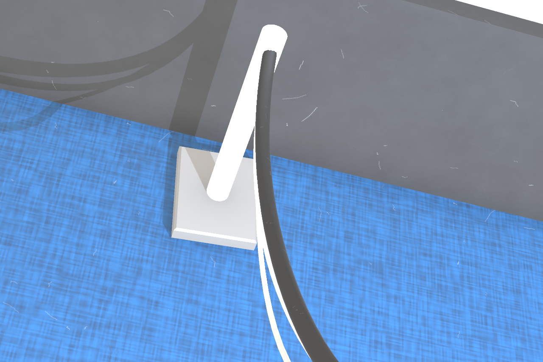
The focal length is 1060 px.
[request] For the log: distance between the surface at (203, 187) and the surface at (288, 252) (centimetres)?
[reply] About 10 cm.
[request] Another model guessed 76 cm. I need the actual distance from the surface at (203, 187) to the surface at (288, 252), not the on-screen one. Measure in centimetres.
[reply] About 10 cm.
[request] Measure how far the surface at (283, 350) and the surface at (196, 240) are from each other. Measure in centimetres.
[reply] About 34 cm.
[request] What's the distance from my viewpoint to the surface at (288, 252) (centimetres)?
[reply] About 99 cm.
